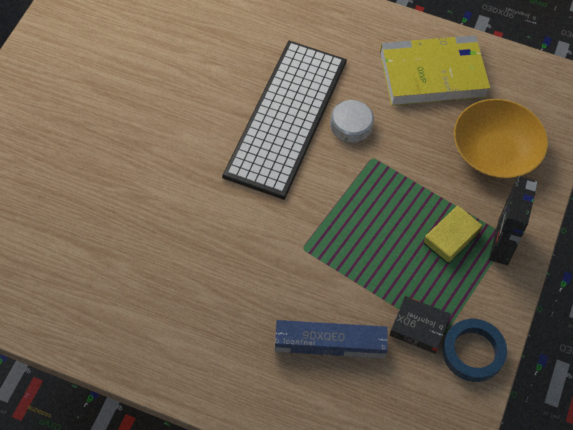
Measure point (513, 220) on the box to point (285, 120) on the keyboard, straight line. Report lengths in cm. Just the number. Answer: 51
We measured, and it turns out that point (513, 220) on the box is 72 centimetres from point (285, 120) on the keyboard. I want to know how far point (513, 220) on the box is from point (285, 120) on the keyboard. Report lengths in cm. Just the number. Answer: 72
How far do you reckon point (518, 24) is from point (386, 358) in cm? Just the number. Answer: 243
